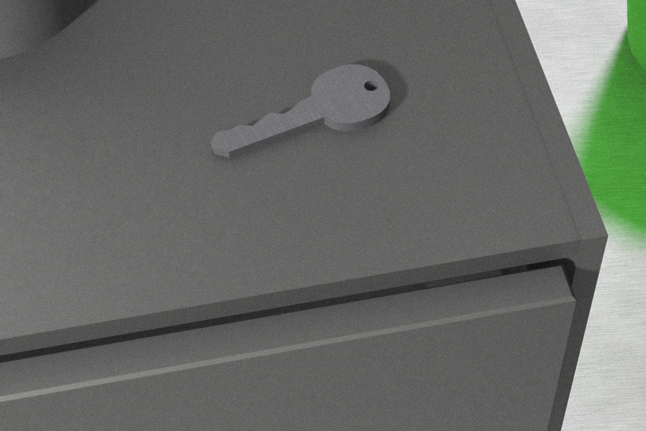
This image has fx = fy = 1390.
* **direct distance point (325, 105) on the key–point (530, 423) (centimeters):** 11.6
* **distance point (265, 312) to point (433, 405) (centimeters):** 15.2
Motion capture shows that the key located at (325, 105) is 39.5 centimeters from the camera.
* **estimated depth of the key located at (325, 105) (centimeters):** 39.5
